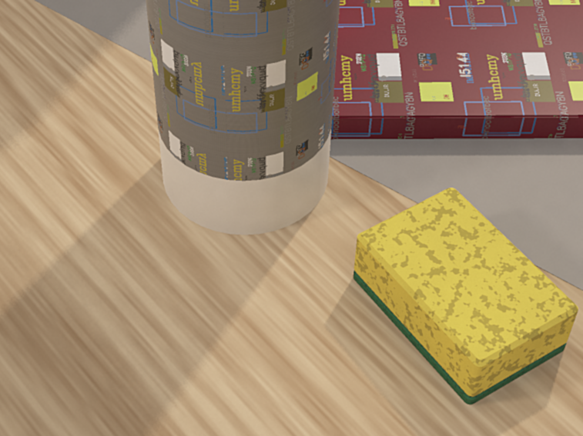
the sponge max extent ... 9.5 centimetres
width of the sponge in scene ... 6.5 centimetres
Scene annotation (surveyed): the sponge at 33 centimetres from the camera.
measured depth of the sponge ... 33 centimetres
